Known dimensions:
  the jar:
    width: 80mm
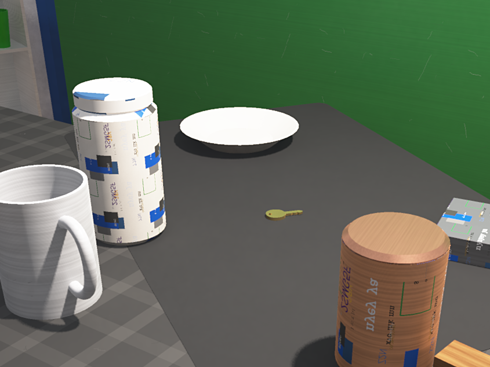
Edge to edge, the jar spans 80mm.
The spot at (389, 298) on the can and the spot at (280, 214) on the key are 334mm apart.
